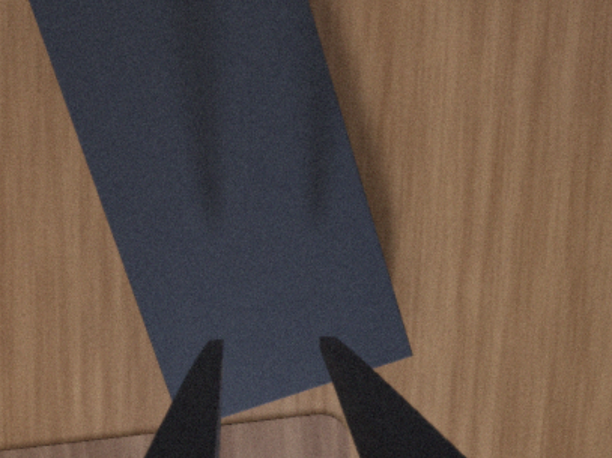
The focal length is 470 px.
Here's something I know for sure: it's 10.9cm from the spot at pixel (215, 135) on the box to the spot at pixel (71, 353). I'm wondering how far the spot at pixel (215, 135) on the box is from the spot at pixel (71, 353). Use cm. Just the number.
10.9
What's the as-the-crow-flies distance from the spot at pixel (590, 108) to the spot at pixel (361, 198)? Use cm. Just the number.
10.7
